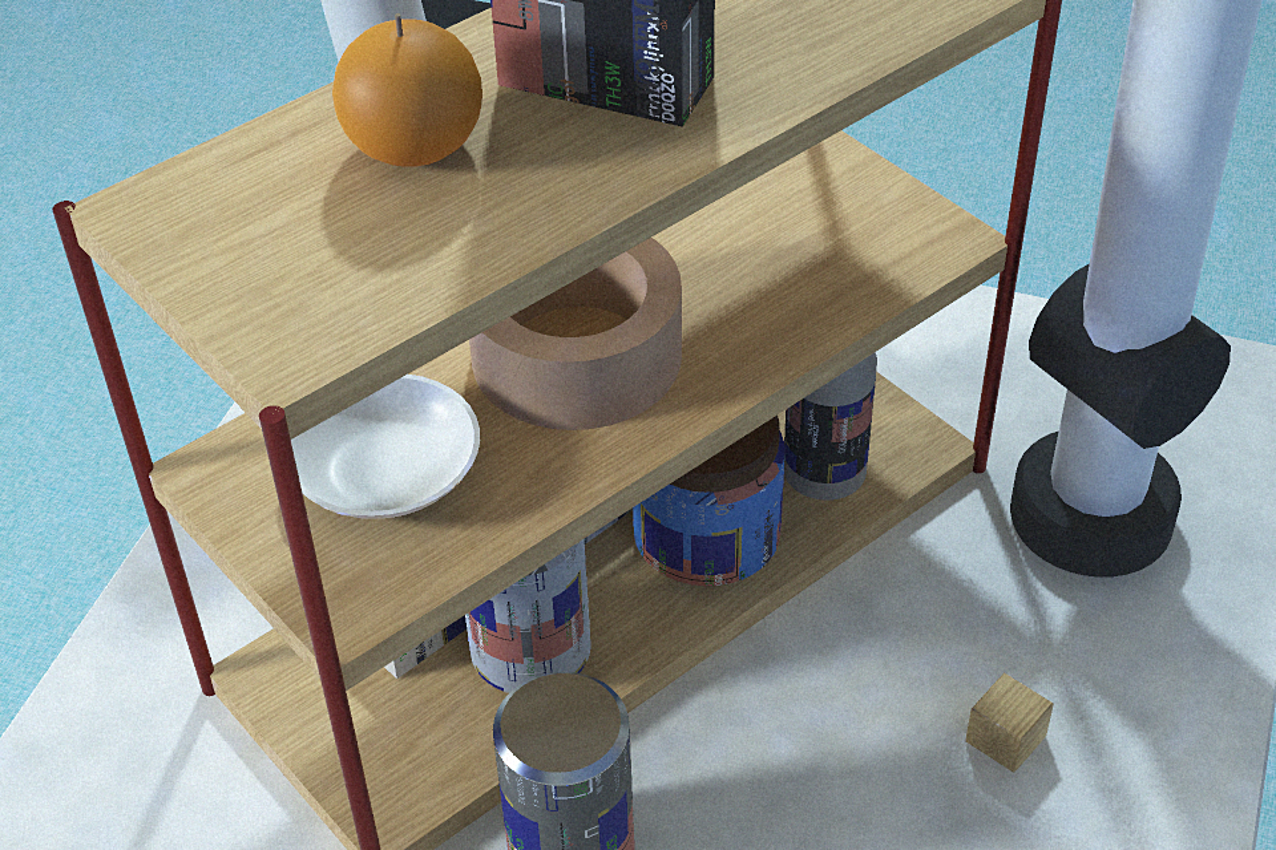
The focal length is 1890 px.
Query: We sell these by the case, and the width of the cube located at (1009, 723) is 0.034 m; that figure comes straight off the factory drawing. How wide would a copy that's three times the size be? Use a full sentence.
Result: Going by the figure you gave, it's 0.102 m.
